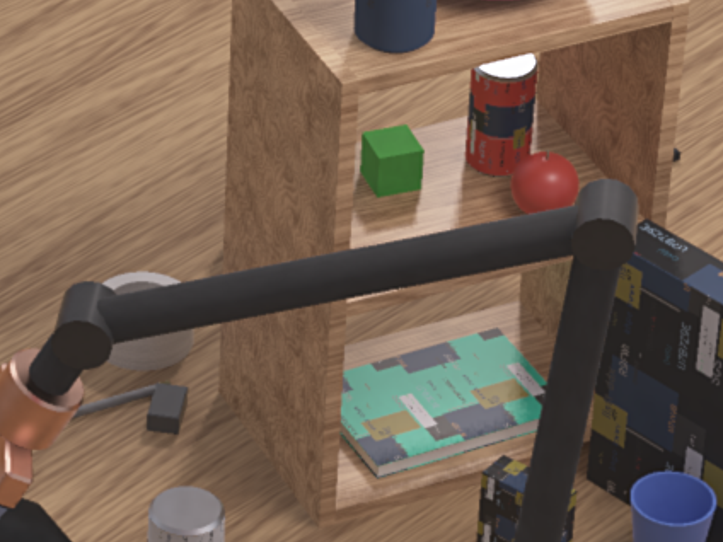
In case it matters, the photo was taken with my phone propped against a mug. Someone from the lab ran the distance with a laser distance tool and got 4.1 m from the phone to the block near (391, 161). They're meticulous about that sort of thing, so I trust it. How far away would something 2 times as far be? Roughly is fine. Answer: 8.2 m
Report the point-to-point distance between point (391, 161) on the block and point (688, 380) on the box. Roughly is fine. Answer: 0.3 m
